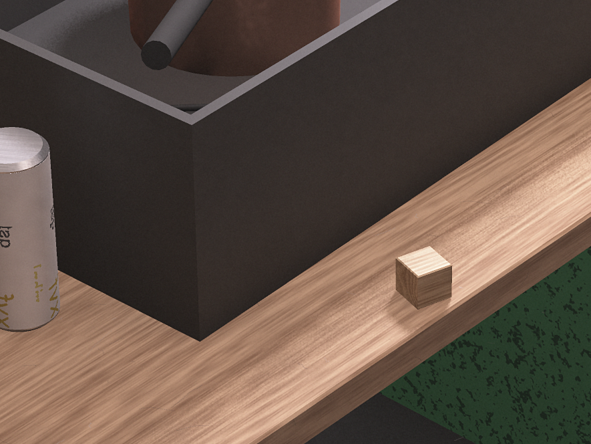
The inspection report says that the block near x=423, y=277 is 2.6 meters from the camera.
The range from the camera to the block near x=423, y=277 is 2.6 meters.
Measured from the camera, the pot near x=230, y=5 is 2.9 meters away.
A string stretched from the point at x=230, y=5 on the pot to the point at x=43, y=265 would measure 0.44 meters.
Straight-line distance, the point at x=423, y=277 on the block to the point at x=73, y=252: 0.31 meters.
